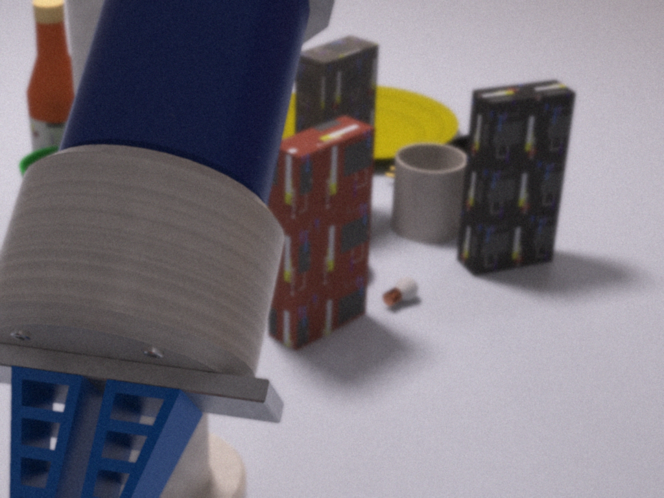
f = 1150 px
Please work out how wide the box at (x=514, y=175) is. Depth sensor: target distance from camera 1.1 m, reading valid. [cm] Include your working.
Distance ≈ 110.0 cm (as stated)
Edge pixels: (464, 173), (563, 182)
Span in the image = sqrt((563 - 464)^2 + (182 - 173)^2) = 99 px
True span = distance * span in the image / focal length = 110.0 * 99 / 1150 = 9.5 cm
